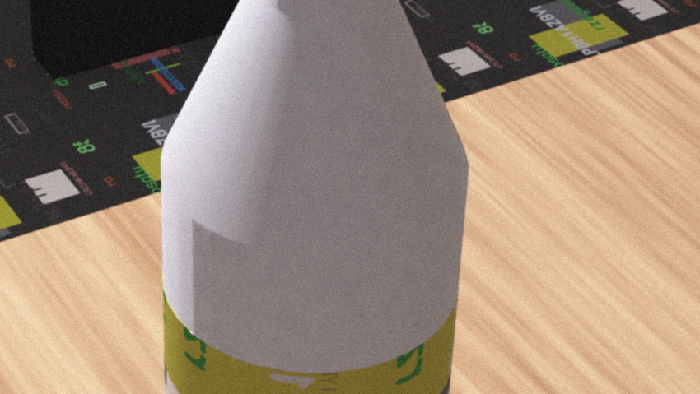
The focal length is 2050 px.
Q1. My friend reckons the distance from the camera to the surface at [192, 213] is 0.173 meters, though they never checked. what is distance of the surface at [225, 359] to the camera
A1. Roughly 0.502 meters from the viewpoint.

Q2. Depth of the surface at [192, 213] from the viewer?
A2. Its depth is about 0.485 meters.

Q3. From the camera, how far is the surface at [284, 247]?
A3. Roughly 0.475 meters from the viewpoint.

